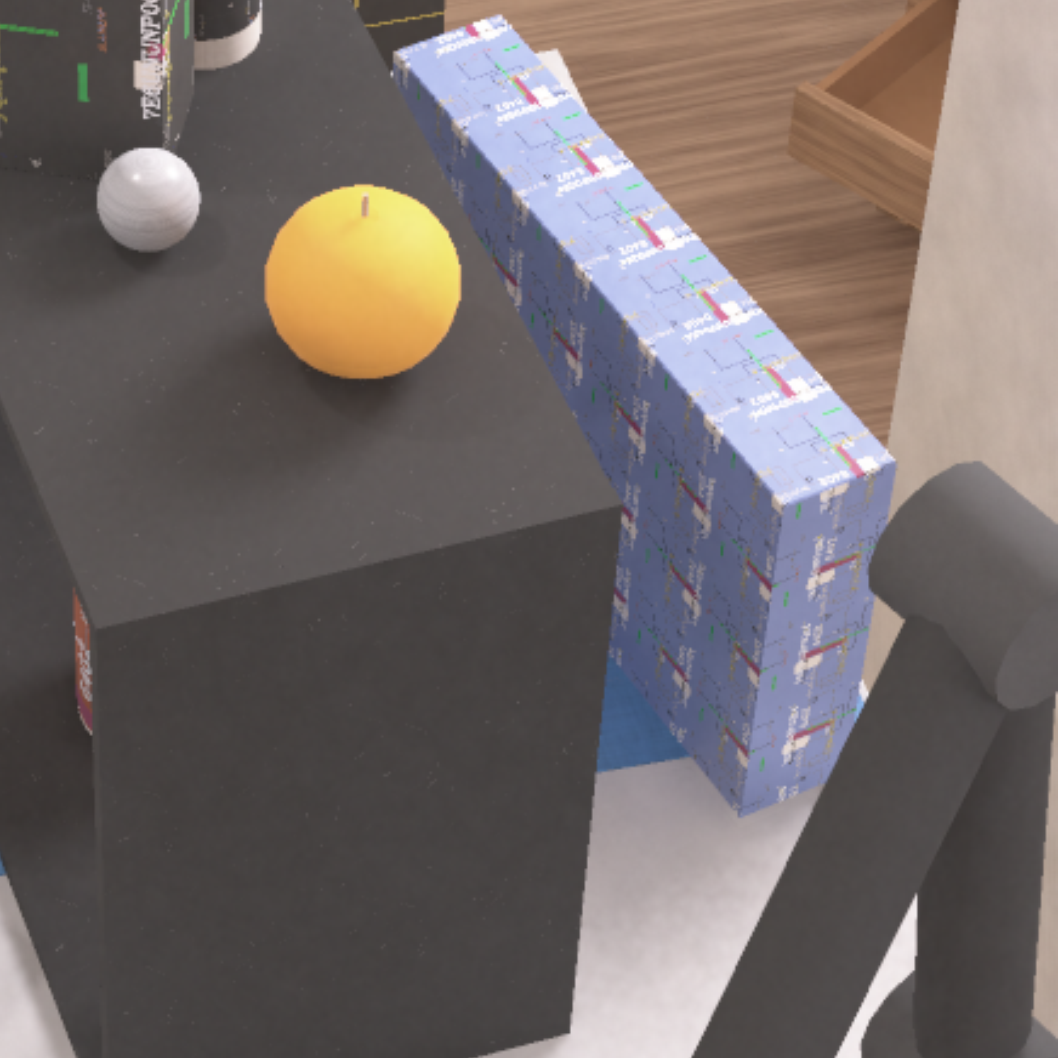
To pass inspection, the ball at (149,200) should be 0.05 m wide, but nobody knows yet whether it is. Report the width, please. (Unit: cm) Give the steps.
Depth: about 172.1 cm
Opposite edges: (98, 200), (197, 200)
Size in the image = 197 - 98 = 99 px
Focal length: about 4480 px
True size = depth * size in the image / focal length = 172.1 * 99 / 4480 = 3.8 cm
